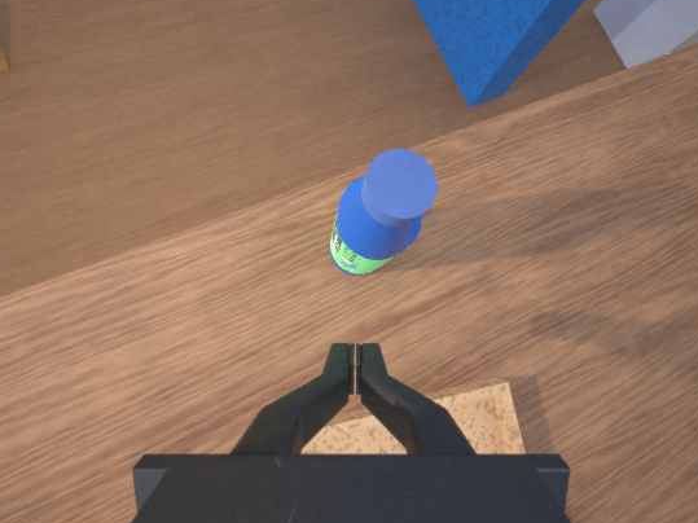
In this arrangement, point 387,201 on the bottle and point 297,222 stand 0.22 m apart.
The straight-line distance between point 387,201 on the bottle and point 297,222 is 0.22 m.
